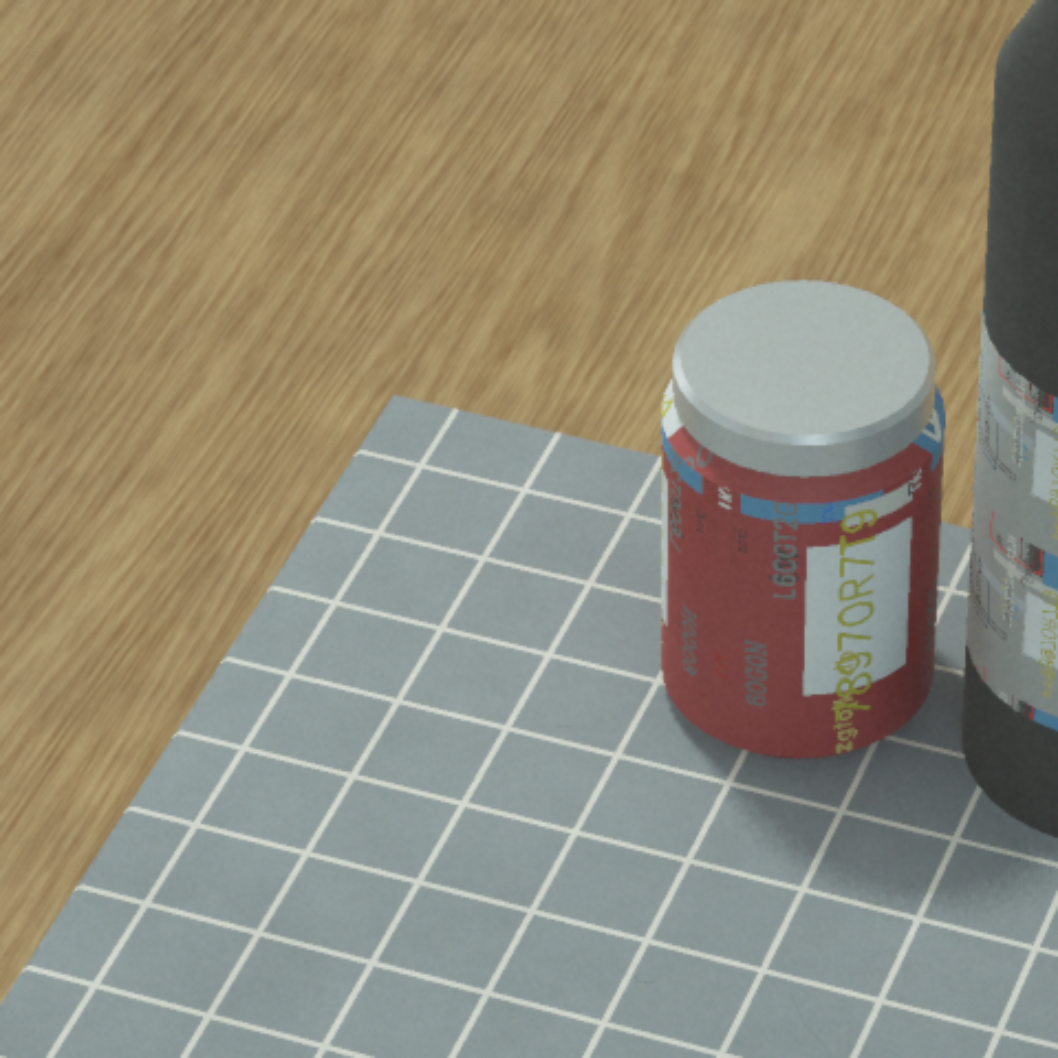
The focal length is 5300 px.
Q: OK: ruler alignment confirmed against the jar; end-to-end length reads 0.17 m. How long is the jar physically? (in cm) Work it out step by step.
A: True span = 17.0 cm, as given
Answer: 17.0 cm
